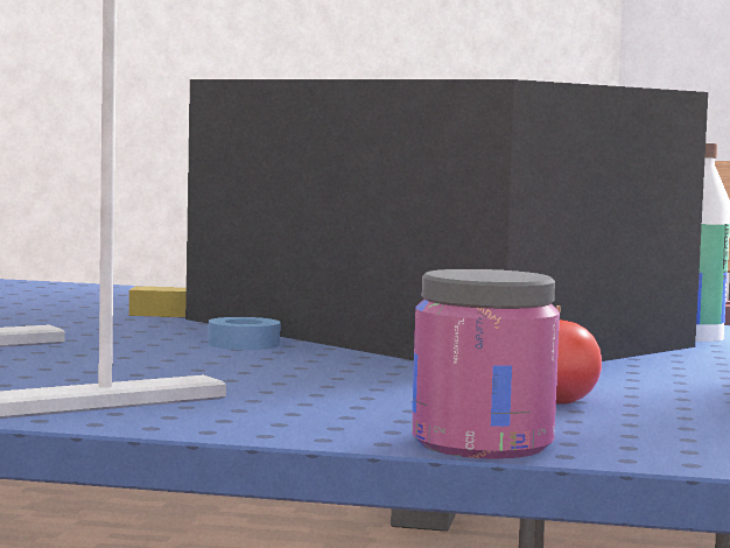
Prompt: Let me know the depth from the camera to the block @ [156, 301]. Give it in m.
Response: 1.391 m

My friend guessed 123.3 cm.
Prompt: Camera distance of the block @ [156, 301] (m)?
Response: 1.391 m

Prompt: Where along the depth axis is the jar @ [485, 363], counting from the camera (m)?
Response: 0.825 m

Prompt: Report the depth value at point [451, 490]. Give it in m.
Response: 0.829 m

